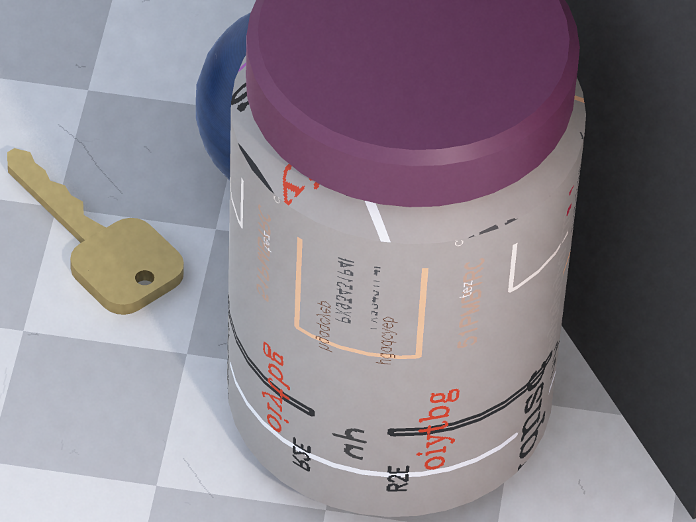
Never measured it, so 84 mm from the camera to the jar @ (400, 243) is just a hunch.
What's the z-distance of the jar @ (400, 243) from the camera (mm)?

Roughly 675 mm

